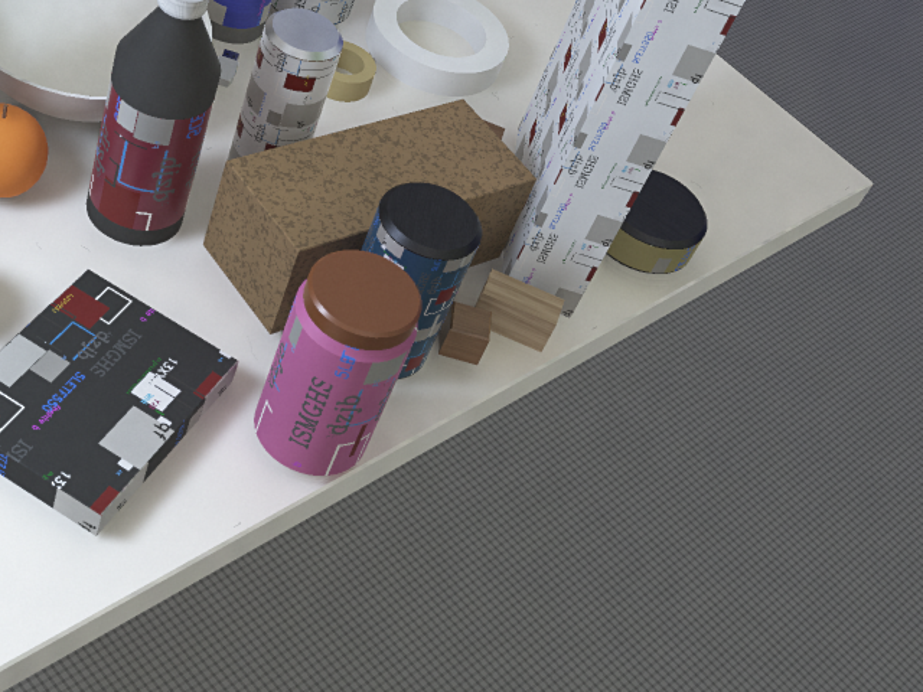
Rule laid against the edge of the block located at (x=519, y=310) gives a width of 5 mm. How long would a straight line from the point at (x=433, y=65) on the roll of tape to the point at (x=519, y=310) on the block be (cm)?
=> It's about 26 cm.
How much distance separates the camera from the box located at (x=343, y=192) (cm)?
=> Estimated at 101 cm.
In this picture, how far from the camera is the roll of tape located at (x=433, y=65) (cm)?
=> It's 122 cm away.
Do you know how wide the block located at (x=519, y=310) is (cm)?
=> About 5 cm, going by the photo. Is 5 mm a typo?
